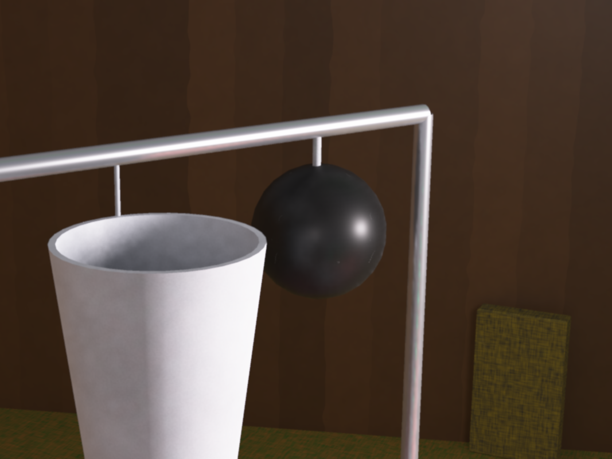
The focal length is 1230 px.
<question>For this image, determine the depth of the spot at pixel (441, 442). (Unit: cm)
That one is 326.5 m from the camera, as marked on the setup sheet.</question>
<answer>I think there's been a mix-up: it looks like 326.5 centimetres, not 326.5 m.</answer>
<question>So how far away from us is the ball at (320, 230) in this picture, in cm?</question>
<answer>57.2 centimetres.</answer>
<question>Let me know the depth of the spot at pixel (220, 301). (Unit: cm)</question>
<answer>47 centimetres.</answer>
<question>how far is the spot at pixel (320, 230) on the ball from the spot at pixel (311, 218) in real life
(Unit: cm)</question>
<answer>0.7 centimetres.</answer>
